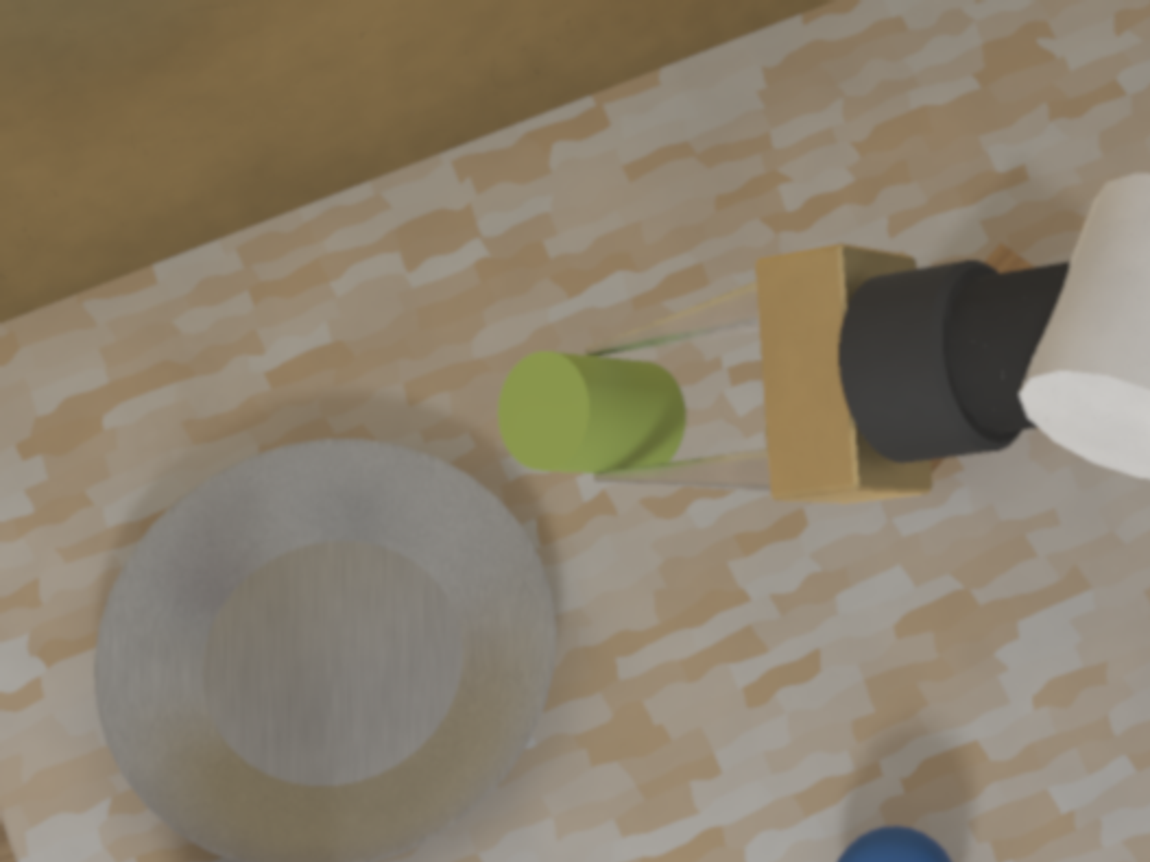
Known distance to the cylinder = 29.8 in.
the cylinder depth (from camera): 29.8 in
